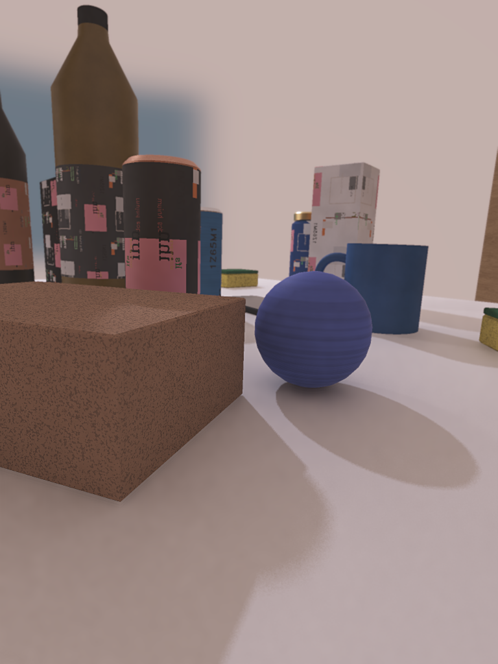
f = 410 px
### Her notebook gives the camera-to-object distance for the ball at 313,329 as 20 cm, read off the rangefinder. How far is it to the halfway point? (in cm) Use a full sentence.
That comes to 10 cm.

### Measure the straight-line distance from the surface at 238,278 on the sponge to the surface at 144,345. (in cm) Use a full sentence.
A straight line from the surface at 238,278 on the sponge to the surface at 144,345 would be 67.4 cm long.

